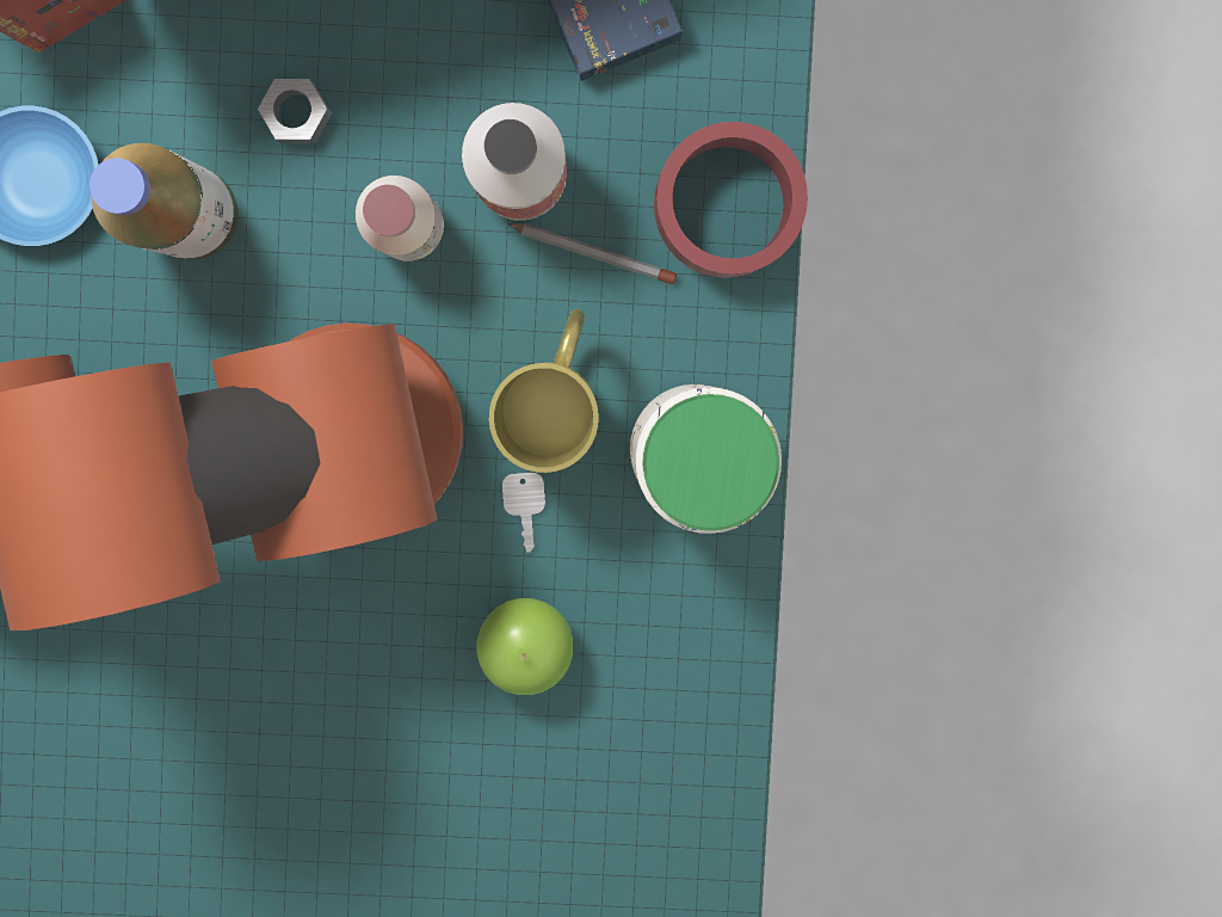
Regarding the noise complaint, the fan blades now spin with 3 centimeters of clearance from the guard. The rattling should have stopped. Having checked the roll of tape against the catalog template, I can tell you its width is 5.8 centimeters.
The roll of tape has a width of 5.8 centimeters.
